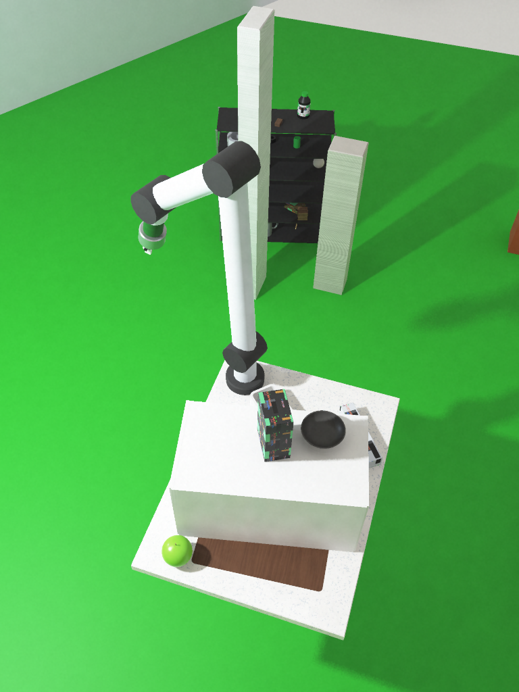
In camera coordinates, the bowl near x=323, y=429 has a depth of 1.73 meters.
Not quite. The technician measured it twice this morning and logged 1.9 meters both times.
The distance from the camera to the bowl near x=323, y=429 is 1.9 meters.
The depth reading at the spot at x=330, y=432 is 1.89 meters.
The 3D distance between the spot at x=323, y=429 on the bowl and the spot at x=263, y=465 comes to 0.21 meters.
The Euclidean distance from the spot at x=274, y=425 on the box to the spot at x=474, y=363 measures 2.07 meters.
